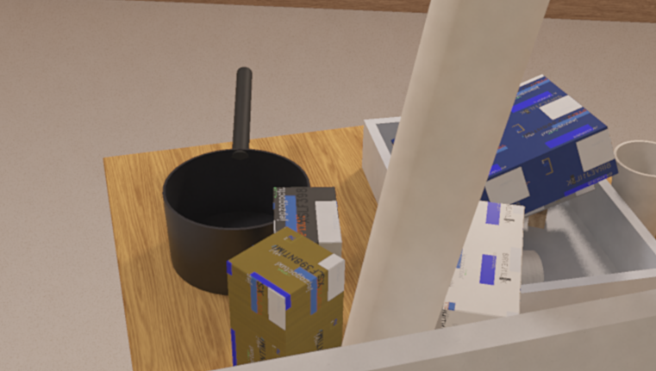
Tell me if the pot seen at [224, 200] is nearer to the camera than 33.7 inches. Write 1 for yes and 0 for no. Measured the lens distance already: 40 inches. 0
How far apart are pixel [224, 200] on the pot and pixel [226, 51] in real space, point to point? 81.8 inches
